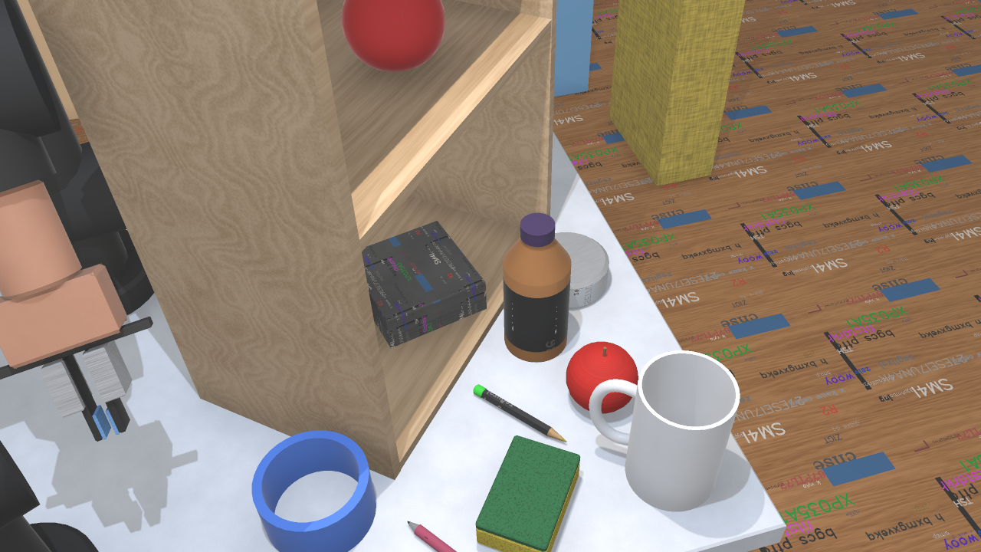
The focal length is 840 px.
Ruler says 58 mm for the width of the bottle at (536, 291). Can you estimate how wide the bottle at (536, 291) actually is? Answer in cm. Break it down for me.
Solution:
Actual span: about 5.8 cm (as stated)
There's nothing to calculate: the width is 5.8 cm.
